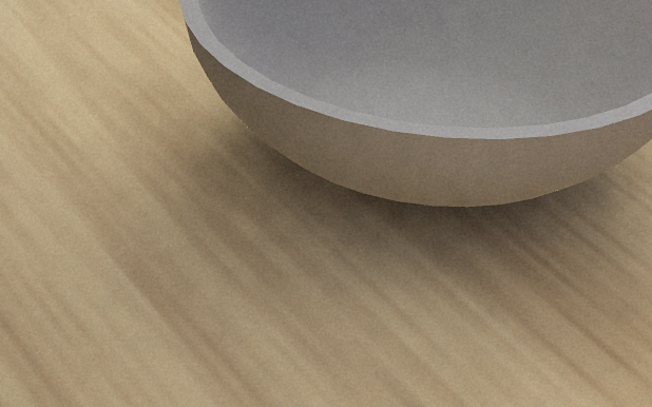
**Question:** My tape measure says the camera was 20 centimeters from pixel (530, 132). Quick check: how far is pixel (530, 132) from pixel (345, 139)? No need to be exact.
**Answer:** It comes to 2 centimeters.

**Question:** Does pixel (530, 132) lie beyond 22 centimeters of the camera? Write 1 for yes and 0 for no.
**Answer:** 0

